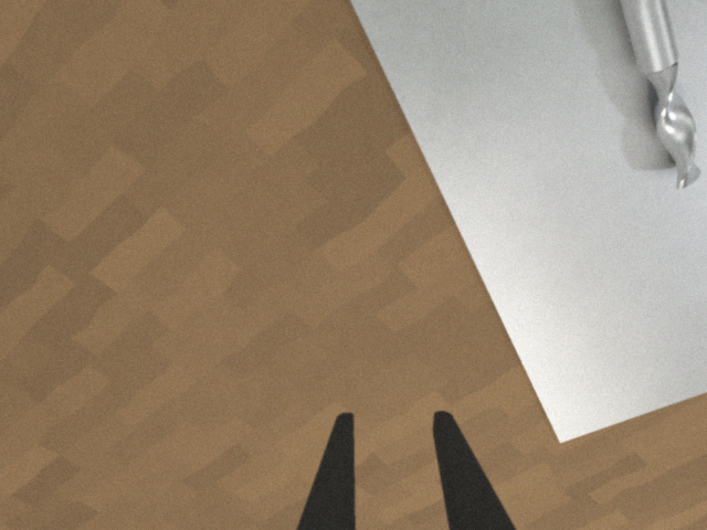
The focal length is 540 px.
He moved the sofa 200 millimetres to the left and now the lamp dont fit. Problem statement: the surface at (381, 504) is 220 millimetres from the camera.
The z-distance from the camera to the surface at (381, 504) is 220 millimetres.
